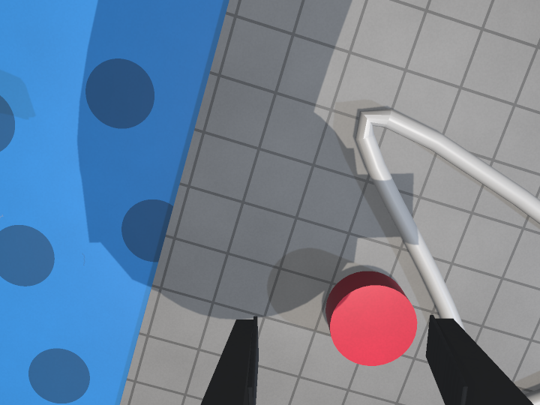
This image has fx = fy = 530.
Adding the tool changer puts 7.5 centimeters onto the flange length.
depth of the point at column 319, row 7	18.2 centimeters
